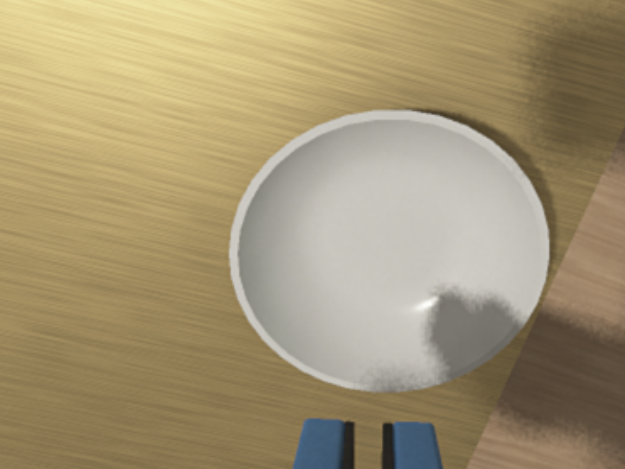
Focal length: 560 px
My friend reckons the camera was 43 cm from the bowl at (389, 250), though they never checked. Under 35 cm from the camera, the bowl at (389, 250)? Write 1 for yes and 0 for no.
1
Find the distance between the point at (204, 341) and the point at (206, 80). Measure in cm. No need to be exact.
11 cm
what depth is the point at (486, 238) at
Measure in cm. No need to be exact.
21 cm
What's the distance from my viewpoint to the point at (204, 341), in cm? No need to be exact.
25 cm
